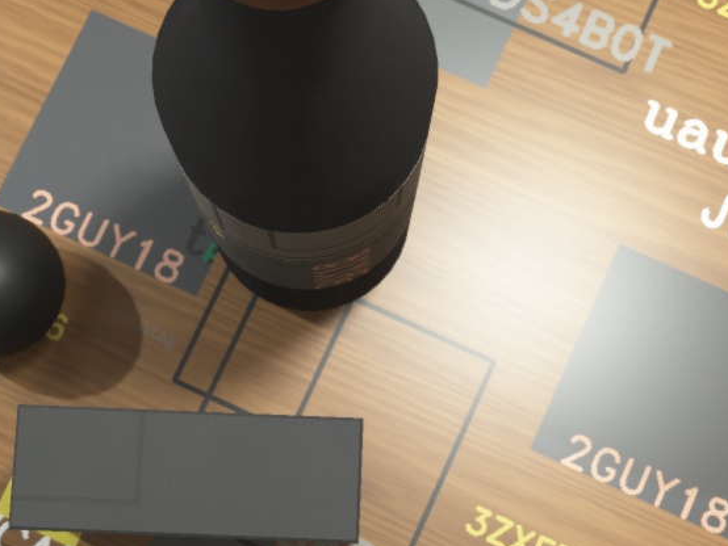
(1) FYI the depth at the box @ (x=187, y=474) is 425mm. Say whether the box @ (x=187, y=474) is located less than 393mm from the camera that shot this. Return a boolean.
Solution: false
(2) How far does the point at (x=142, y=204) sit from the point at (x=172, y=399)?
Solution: 73mm
